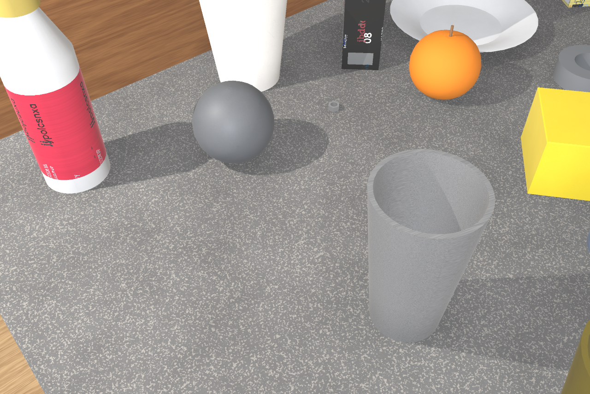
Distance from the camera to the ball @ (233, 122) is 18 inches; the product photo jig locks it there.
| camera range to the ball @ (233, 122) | 18 inches. |
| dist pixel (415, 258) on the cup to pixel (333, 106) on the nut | 11 inches. |
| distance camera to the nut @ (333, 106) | 22 inches. |
